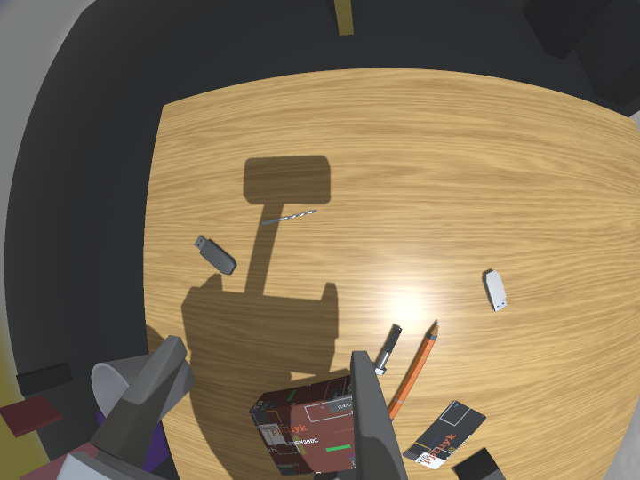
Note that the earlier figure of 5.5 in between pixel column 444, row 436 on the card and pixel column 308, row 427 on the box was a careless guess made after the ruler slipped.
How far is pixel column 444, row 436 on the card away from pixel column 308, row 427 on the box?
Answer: 5.9 in
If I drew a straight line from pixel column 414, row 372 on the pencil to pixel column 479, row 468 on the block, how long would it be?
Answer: 6.1 in
